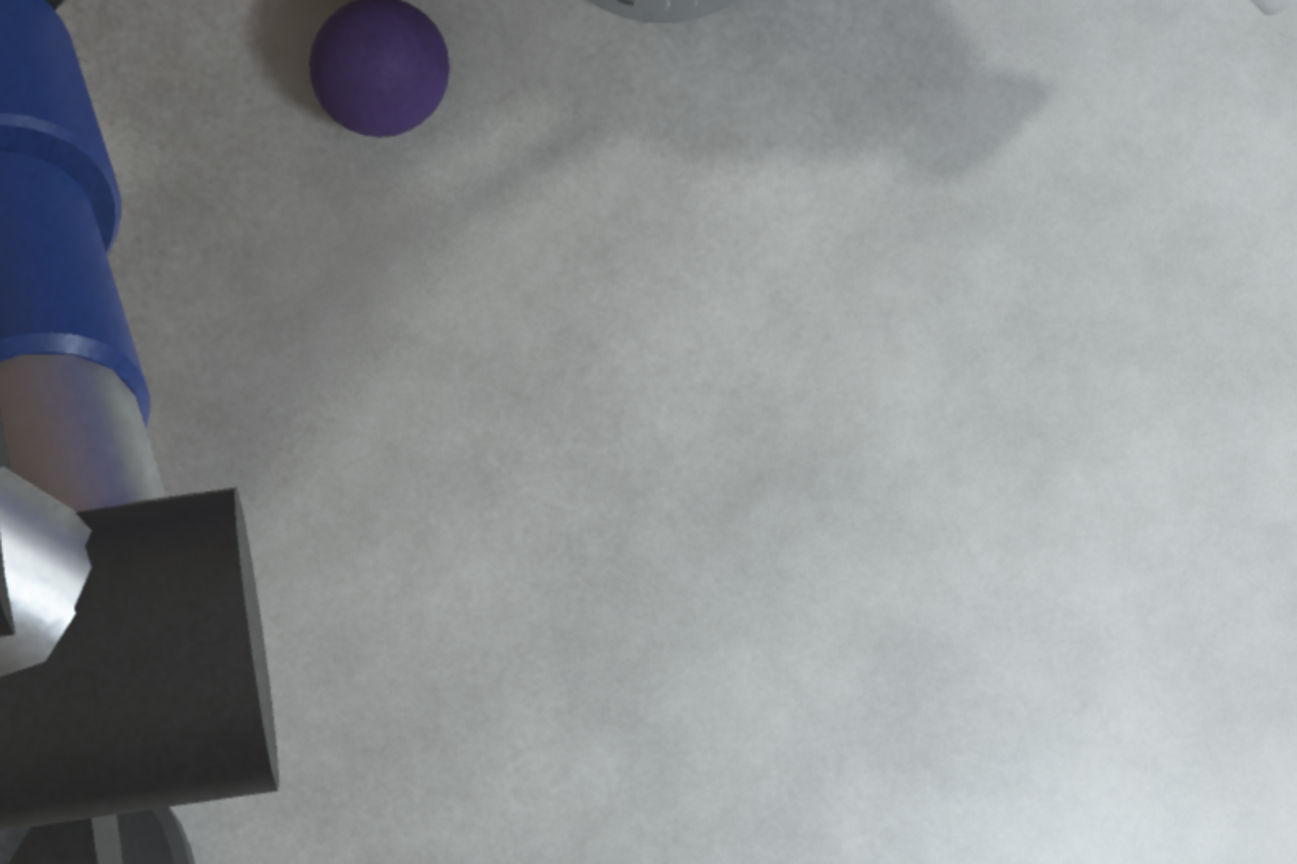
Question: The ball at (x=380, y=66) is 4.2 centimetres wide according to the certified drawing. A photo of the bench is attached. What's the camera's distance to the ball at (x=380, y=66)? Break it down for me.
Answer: Actual span = 4.2 cm (from the question)
Opposite edges: (330, 115), (428, 17)
Span in pixels = sqrt((428 - 330)^2 + (115 - 17)^2) = 139 px
Focal length ≈ 3660 px
Distance from the camera = focal length * actual span / span in pixels = 3660 * 4.2 / 139 = 110.6 cm
